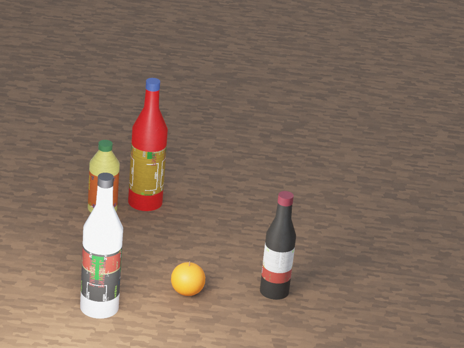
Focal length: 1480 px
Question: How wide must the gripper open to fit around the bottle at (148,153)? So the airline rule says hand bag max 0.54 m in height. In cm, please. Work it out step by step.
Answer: Depth ≈ 318.9 cm
Edges: (131, 143), (166, 145)
Apparent span = √((166 - 131)² + (145 - 143)²) = 35 px
True span = depth · apparent span / focal length = 318.9 · 35 / 1480 = 7.5 cm
